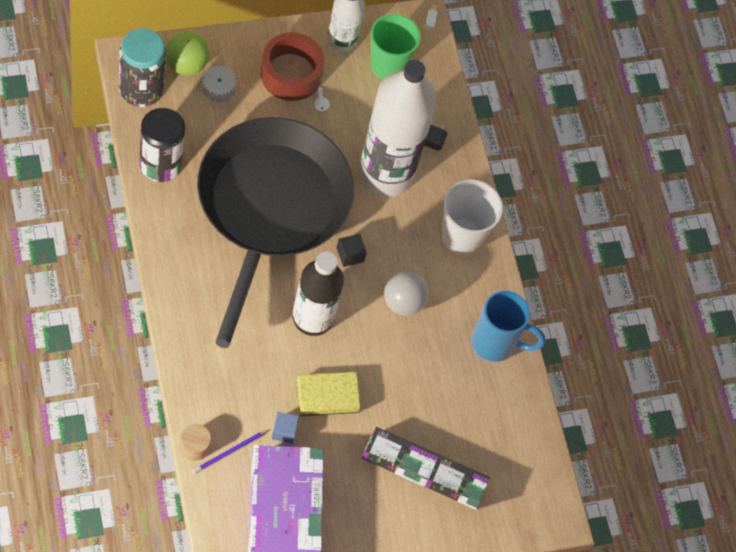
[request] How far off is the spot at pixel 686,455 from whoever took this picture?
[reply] ~3.62m.
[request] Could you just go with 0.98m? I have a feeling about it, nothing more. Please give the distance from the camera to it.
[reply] ~3.62m.
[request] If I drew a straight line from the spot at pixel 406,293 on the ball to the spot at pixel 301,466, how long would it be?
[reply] ~0.32m.
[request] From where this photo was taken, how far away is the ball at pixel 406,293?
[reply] ~2.93m.
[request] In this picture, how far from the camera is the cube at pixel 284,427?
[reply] ~2.85m.
